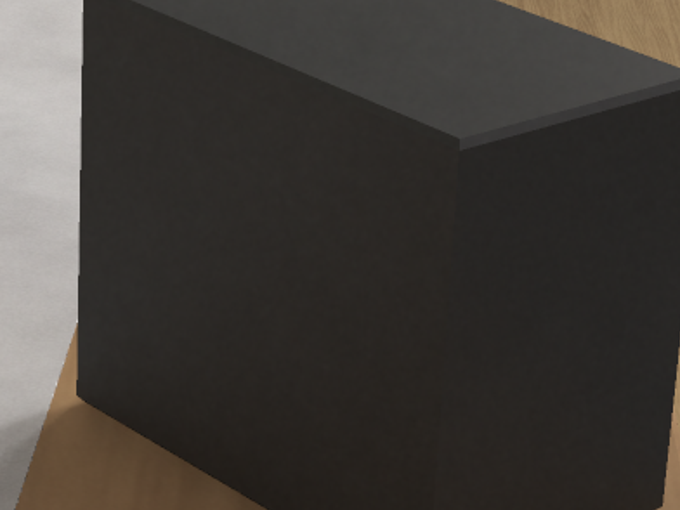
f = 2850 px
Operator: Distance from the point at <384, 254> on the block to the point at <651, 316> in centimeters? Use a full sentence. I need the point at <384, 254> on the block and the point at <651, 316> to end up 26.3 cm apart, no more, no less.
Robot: The distance from the point at <384, 254> on the block to the point at <651, 316> is 6 cm.
